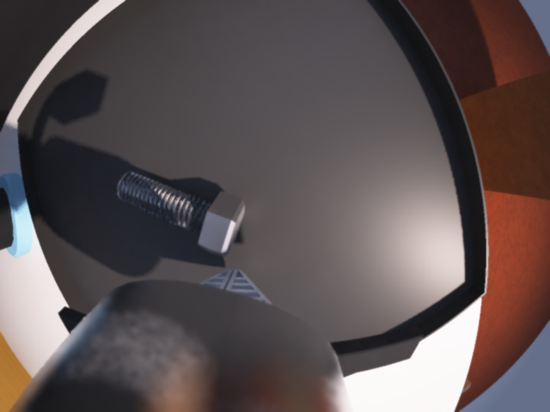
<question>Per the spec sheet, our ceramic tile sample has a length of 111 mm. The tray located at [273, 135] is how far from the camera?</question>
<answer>Around 100 mm.</answer>
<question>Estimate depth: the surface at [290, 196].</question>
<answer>Around 104 mm.</answer>
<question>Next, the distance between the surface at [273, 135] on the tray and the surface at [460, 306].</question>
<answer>Around 171 mm.</answer>
